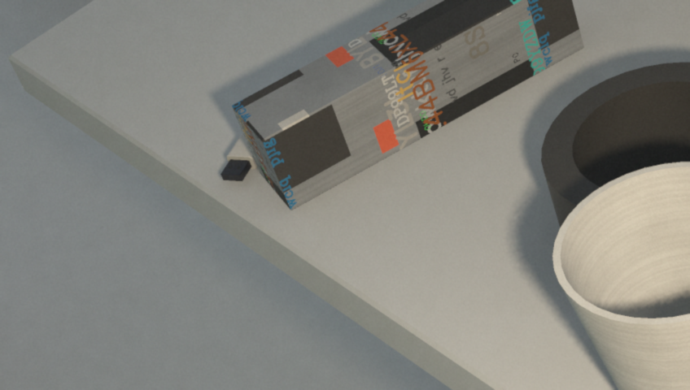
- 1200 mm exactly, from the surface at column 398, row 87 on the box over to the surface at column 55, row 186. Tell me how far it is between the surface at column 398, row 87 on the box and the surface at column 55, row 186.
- 1200 mm
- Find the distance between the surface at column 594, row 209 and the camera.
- 600 mm
